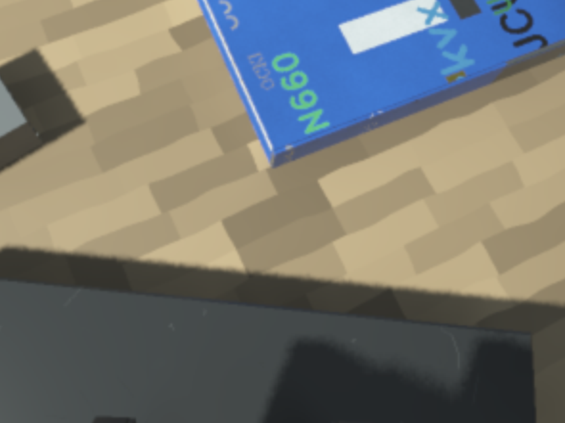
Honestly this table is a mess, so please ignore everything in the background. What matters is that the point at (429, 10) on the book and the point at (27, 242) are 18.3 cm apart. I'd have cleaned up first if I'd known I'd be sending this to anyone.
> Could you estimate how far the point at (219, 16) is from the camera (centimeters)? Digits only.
24.9
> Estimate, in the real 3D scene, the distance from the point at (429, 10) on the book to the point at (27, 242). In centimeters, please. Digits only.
18.3
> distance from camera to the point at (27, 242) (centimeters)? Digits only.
24.1
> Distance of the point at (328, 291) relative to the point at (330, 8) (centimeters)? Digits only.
11.3
